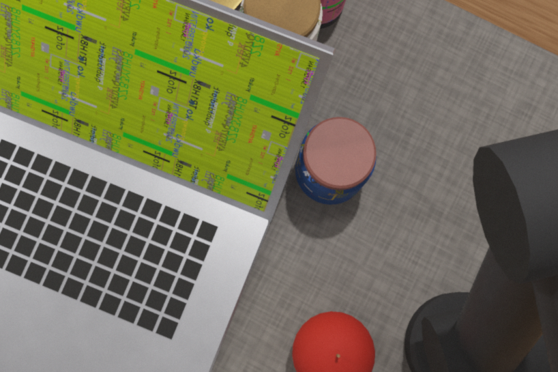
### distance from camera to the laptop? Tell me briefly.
About 801mm.

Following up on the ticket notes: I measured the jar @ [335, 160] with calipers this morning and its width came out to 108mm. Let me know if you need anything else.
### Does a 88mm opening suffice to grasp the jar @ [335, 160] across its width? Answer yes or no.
No.

